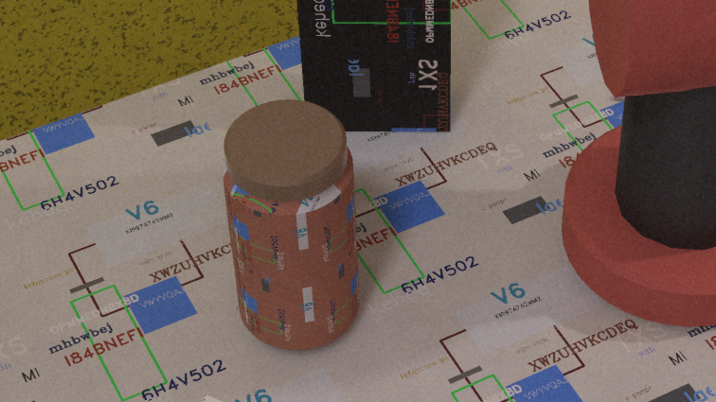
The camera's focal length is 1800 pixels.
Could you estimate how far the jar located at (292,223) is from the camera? 0.901 m, roughly.
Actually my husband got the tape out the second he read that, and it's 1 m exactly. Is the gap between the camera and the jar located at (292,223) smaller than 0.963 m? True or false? False
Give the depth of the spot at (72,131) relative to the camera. The depth is 1.225 m.
